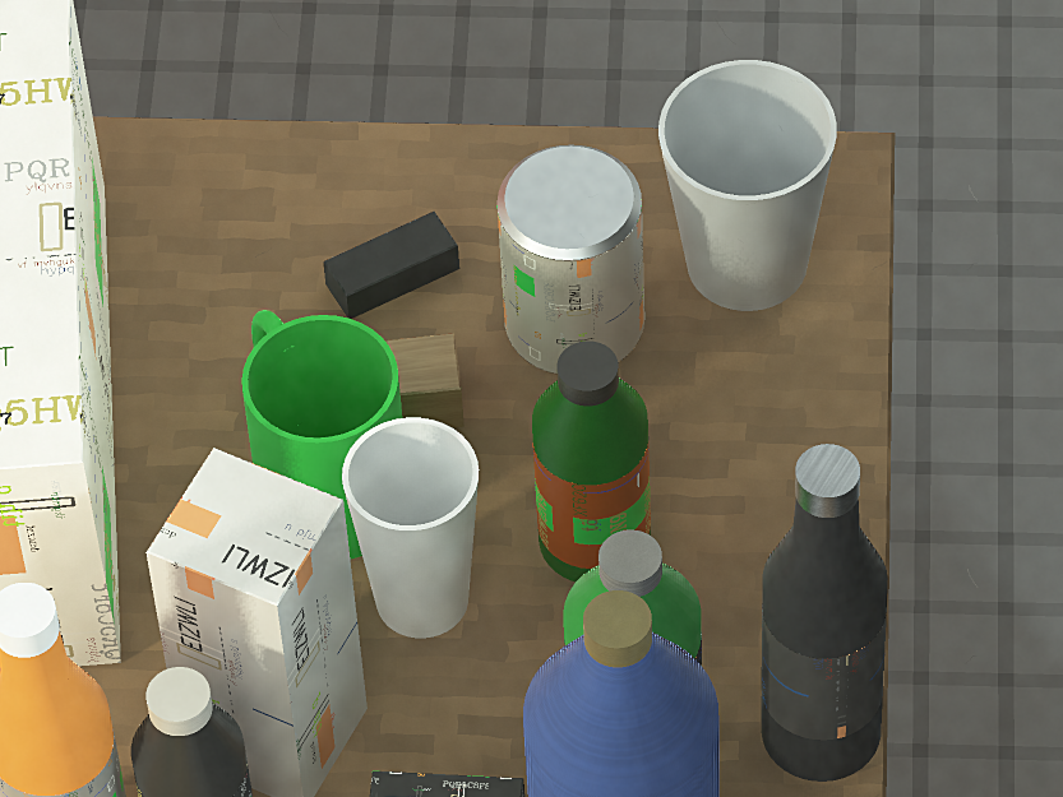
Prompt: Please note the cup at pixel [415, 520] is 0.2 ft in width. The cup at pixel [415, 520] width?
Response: From what you told me, 0.2 ft.

